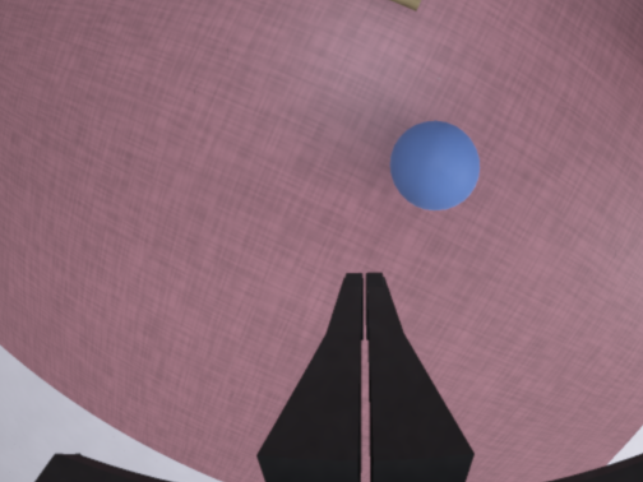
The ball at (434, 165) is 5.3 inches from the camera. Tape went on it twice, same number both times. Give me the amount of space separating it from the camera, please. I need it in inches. 5.3
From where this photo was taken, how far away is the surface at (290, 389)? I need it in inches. 8.7
